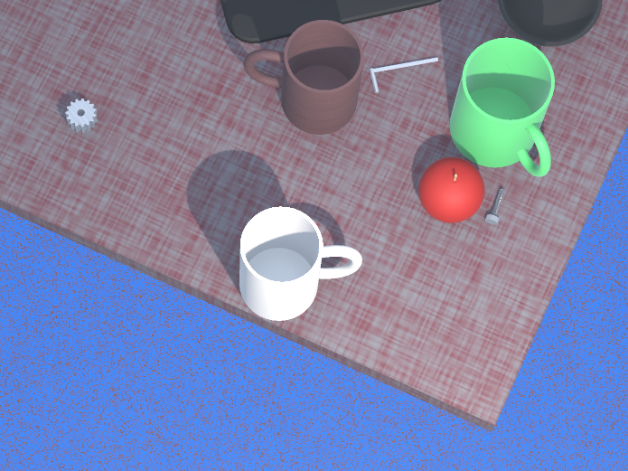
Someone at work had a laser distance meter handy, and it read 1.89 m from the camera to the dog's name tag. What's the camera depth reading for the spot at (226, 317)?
2.68 m
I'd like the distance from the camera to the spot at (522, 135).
1.88 m
